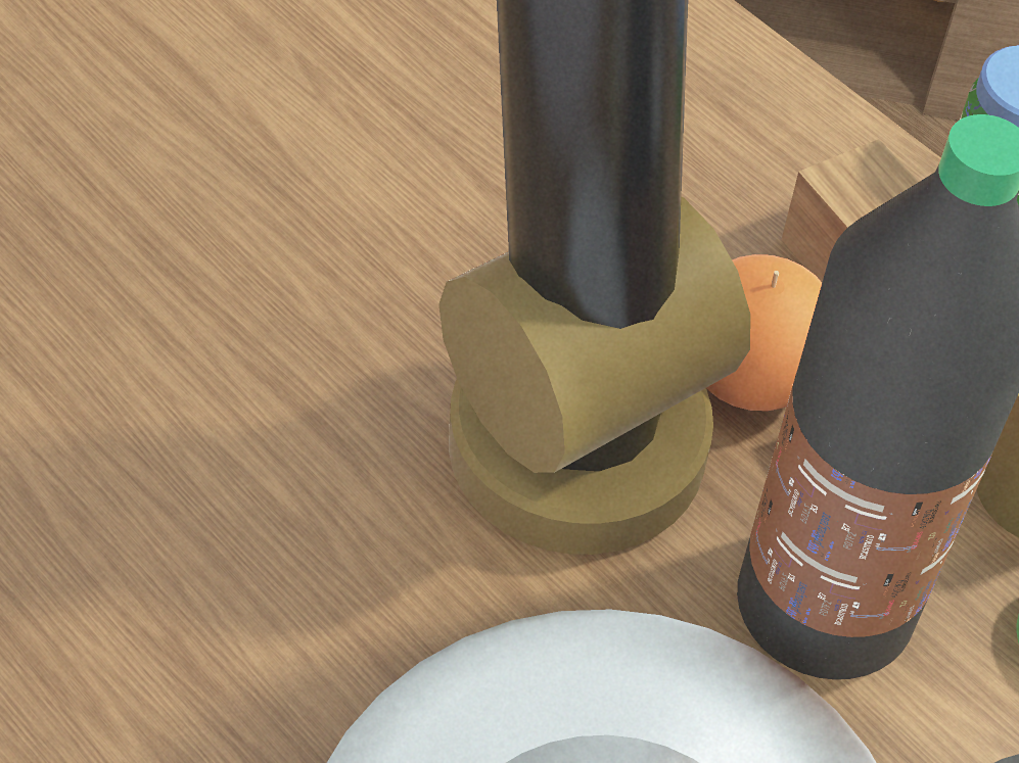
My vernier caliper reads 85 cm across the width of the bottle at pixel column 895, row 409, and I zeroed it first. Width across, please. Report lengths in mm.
I think there's been a mix-up: it looks like 85 mm, not 85 cm.
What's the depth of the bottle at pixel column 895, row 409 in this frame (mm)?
Approx. 722 mm.
